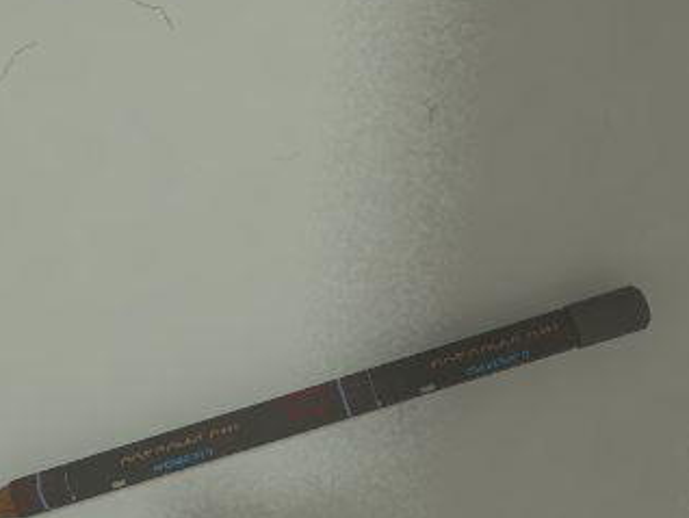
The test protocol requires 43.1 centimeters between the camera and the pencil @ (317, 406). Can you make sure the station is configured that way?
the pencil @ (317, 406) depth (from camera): 20.3 centimeters
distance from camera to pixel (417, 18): 19.4 centimeters
